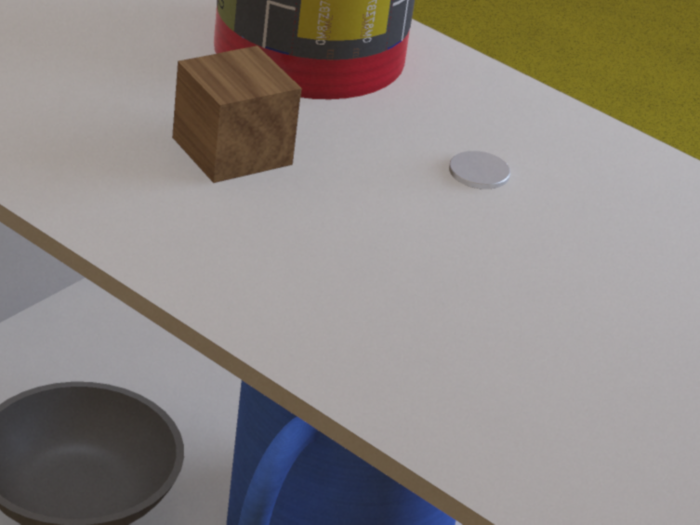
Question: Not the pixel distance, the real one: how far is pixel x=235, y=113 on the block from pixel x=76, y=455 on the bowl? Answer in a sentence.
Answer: In the real scene, pixel x=235, y=113 on the block and pixel x=76, y=455 on the bowl are separated by 222 mm, point to point.

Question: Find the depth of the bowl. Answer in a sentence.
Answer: The bowl has a depth from the camera of 683 mm.

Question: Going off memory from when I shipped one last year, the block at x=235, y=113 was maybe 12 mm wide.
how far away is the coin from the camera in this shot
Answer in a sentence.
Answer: The camera sees the coin at a depth of 553 mm.

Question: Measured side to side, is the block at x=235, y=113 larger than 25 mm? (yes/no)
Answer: Yes

